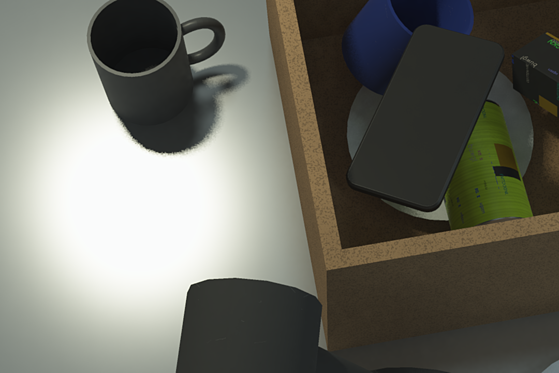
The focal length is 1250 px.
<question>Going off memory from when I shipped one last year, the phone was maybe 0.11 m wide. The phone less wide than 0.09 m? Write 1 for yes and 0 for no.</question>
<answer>1</answer>
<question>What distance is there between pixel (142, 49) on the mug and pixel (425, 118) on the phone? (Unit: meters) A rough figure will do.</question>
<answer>My estimate is 0.33 m.</answer>
